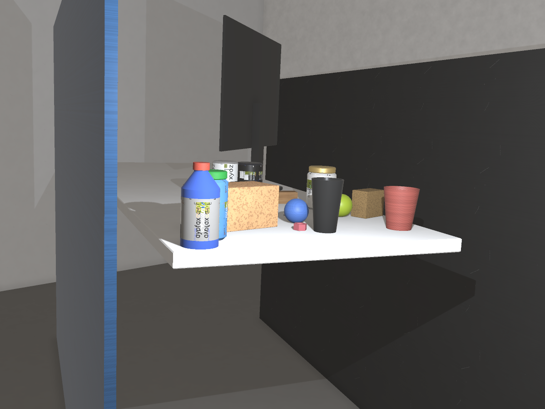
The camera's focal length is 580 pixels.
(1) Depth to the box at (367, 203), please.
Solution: 1438 mm
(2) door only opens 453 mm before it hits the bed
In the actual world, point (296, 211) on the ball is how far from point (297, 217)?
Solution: 16 mm
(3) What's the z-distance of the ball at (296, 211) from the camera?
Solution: 1304 mm
